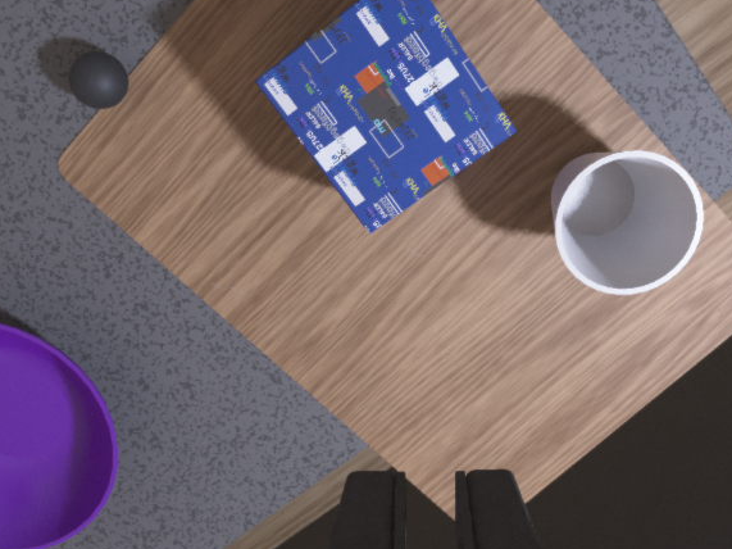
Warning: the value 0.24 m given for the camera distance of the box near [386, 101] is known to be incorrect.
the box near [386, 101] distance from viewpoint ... 0.354 m
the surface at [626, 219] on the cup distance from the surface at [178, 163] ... 0.275 m
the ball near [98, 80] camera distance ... 0.411 m
